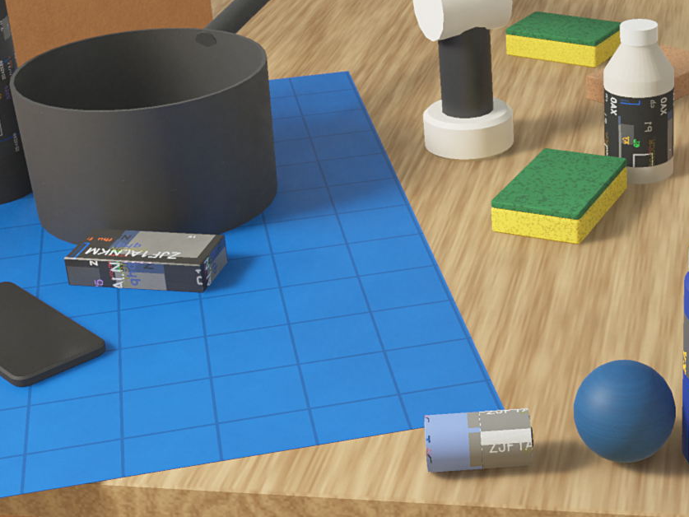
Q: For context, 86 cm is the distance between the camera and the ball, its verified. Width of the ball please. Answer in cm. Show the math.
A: Distance from the camera ≈ 86.0 cm (from the question)
Edge pixels: (574, 411), (675, 411)
Apparent size = 675 − 574 = 101 px
Focal length ≈ 1510 px
Physical size = distance from the camera × apparent size / focal length = 86.0 × 101 / 1510 = 5.8 cm
